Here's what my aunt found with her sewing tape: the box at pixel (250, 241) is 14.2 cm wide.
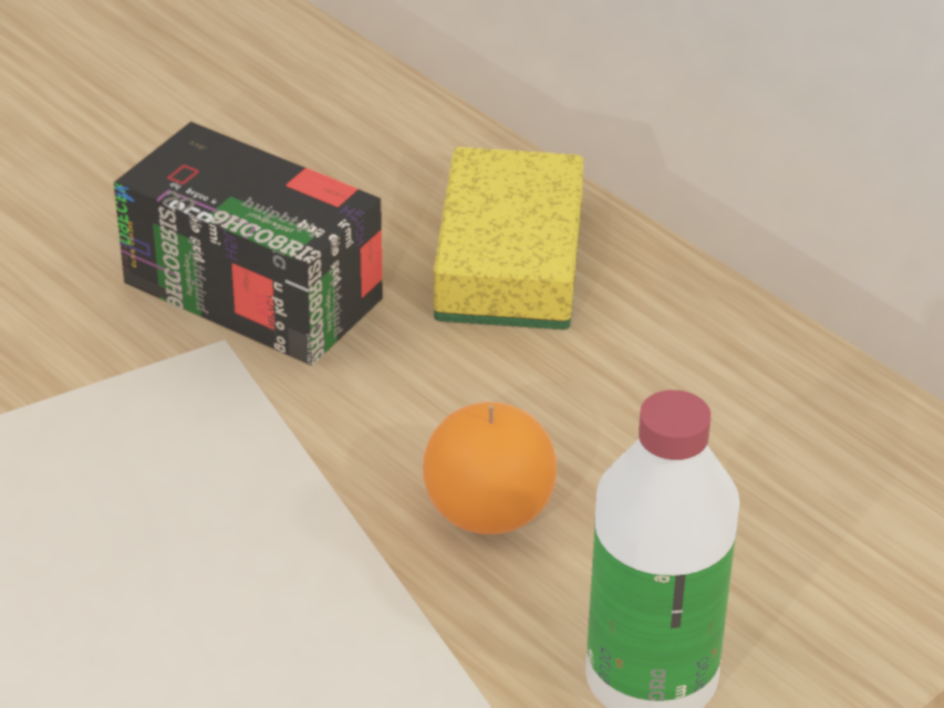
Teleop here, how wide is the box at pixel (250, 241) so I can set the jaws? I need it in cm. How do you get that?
Actual size ≈ 14.2 cm (given)
There's nothing to calculate: the width is 14.2 cm.
